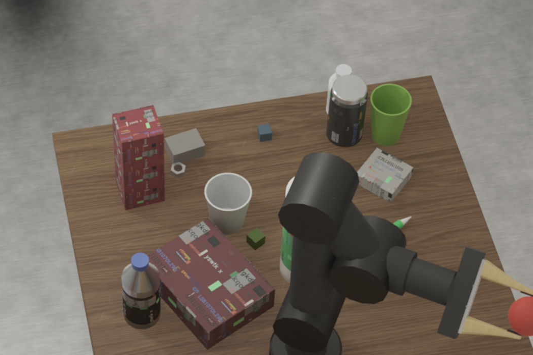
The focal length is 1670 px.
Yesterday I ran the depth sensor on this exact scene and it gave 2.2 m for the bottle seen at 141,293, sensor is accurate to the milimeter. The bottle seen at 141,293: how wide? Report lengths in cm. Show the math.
Distance ≈ 220.0 cm, as given
Edges: (122, 291), (159, 290)
Size in pixels = sqrt((159 - 122)^2 + (291 - 290)^2) = 37 px
Real size = distance * size in pixels / focal length = 220.0 * 37 / 1670 = 4.9 cm
